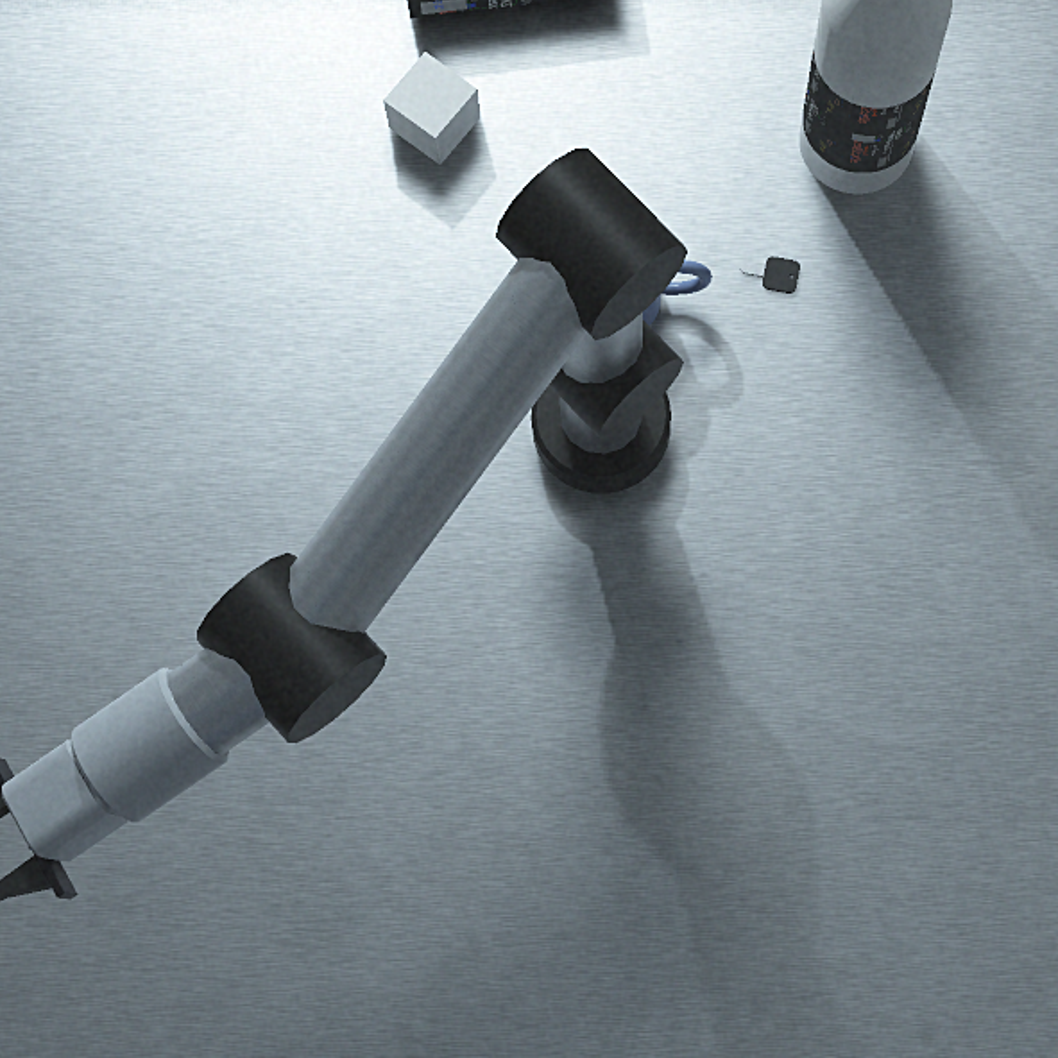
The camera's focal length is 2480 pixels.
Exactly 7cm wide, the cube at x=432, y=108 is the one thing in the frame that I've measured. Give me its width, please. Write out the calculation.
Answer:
Physical size = 7.0 cm (as stated)
No estimate is needed, so the answer is 7.0 cm.
